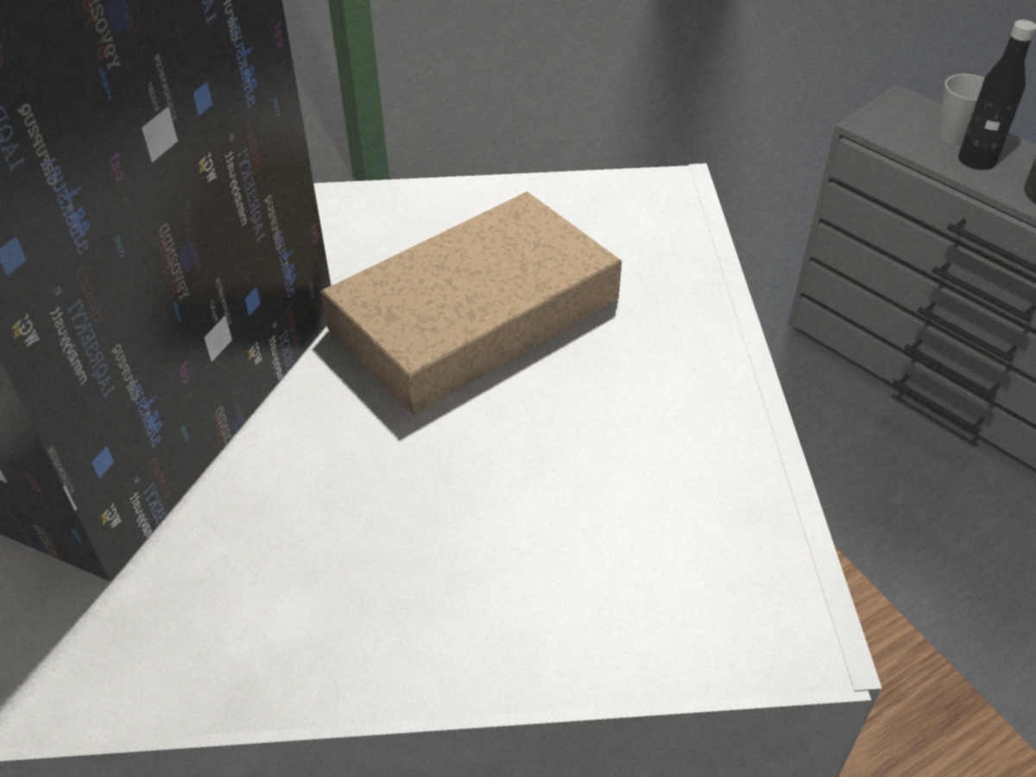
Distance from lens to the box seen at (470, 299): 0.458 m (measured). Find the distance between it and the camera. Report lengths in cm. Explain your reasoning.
Distance from the camera ≈ 45.8 cm (given)
No estimate is needed, so the answer is 45.8 cm.
